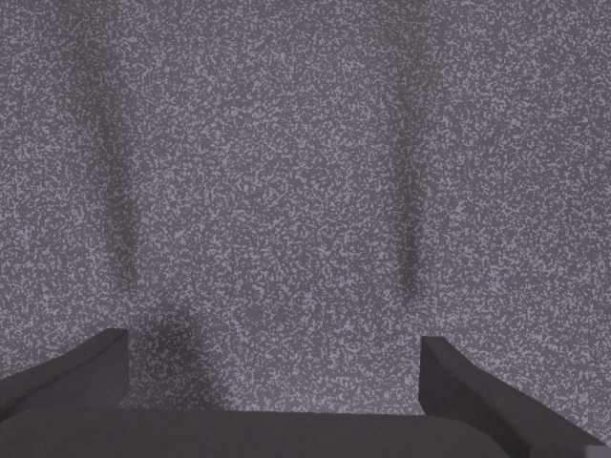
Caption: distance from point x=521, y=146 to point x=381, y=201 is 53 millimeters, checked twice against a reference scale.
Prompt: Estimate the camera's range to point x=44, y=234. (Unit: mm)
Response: The depth is 166 millimeters.

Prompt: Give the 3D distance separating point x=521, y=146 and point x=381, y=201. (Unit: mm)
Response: Straight line: 53 millimeters.

